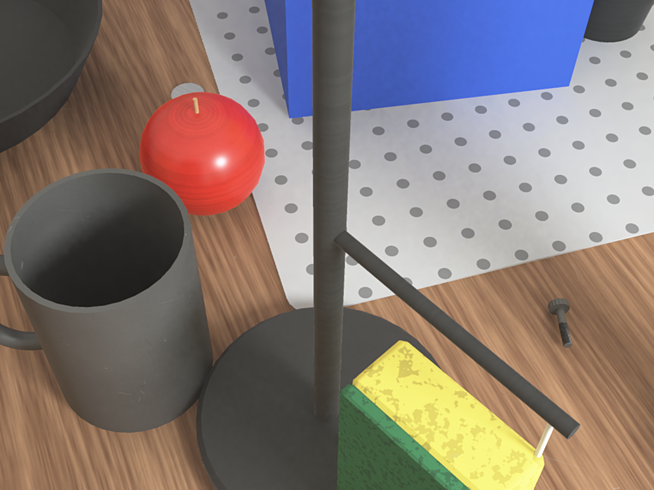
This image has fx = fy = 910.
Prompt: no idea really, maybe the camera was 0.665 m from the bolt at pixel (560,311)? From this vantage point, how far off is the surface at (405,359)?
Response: It's roughly 0.352 m from the lens.

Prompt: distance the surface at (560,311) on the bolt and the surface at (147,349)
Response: About 0.236 m.

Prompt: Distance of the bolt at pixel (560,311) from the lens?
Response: 0.52 m.

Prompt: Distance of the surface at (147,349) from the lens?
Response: I'd say 0.426 m.

